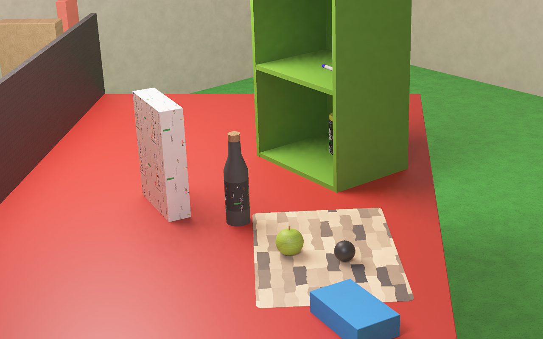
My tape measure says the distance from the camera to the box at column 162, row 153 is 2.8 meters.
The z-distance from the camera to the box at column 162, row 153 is 2.8 meters.
